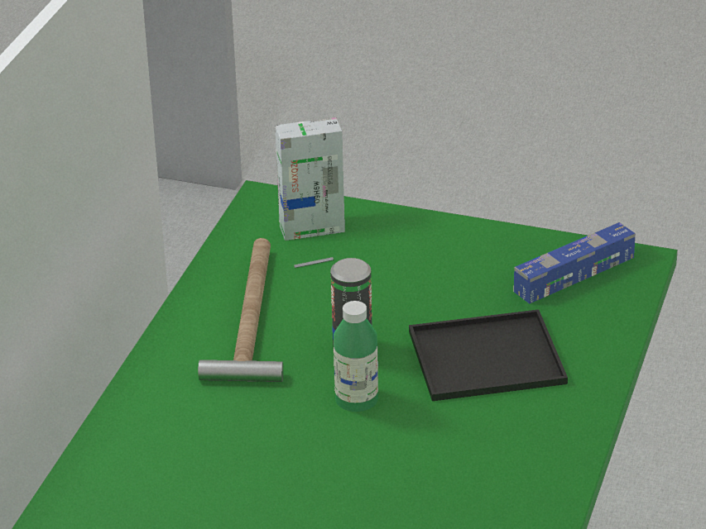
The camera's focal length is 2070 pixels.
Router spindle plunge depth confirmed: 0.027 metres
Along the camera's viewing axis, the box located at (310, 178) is 3 metres out.
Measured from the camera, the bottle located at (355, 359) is 2.6 metres away.
